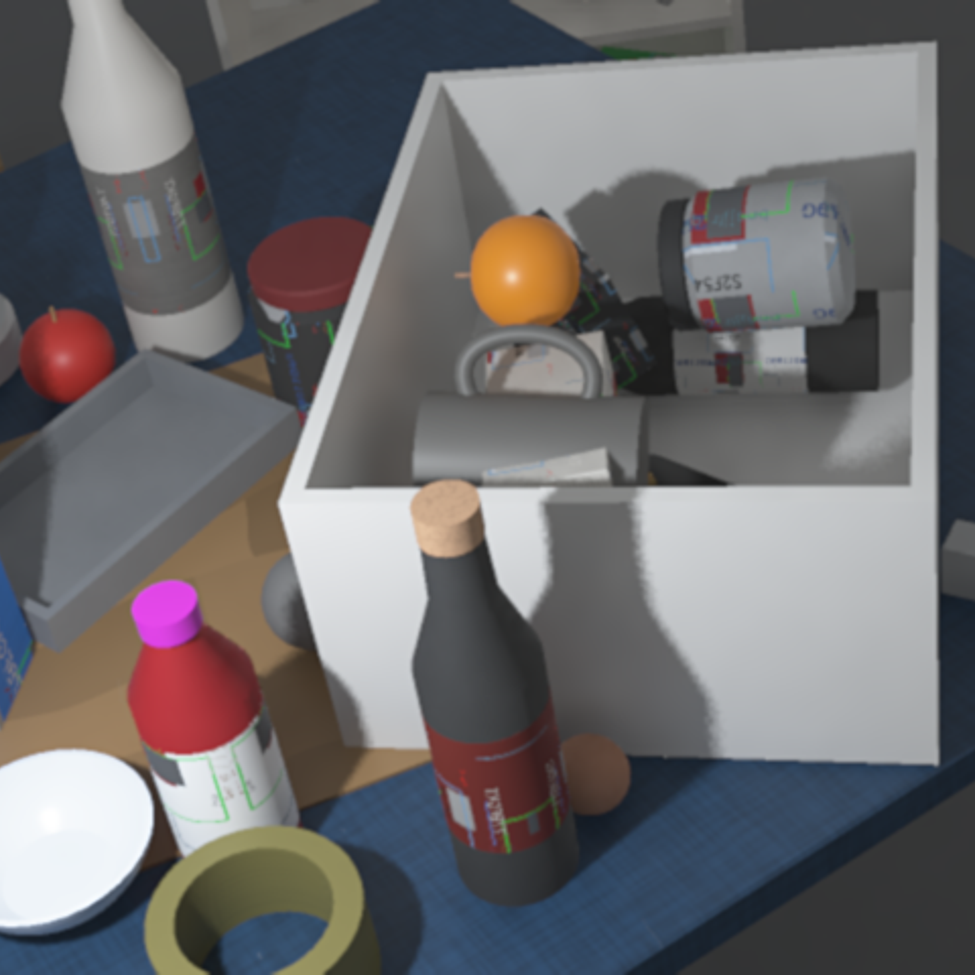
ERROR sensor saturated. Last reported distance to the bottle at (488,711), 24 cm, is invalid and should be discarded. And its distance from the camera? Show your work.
Real span ≈ 5.9 cm
Opposite edges: (418, 706), (548, 680)
Apparent span = √((548 - 418)² + (706 - 680)²) = 133 px
Focal length ≈ 2100 px
Depth = focal length × real span / apparent span = 2100 × 5.9 / 133 = 93.2 cm
